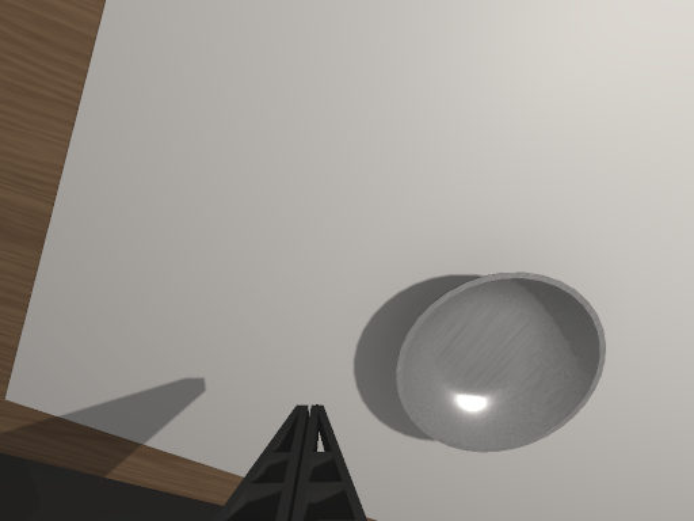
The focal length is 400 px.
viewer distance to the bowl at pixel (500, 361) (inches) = 9
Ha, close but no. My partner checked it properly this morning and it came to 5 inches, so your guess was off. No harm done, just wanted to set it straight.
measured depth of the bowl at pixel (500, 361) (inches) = 5
